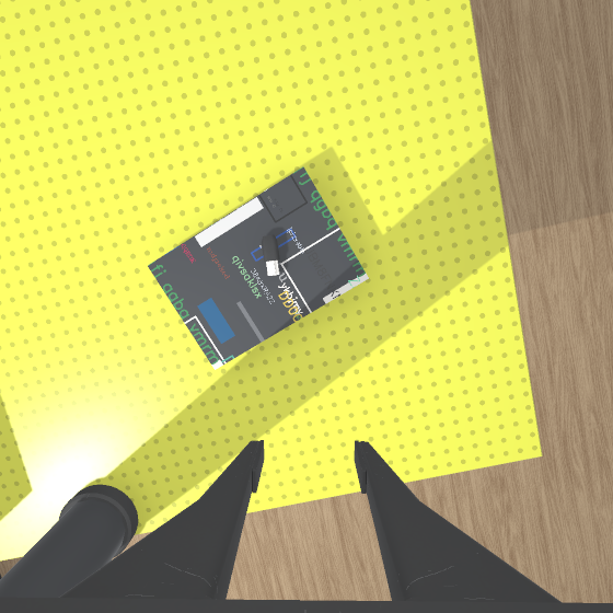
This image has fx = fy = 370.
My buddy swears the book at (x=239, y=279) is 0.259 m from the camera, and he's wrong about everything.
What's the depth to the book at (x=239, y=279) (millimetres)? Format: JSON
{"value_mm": 395}
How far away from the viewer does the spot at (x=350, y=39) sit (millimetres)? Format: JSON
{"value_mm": 394}
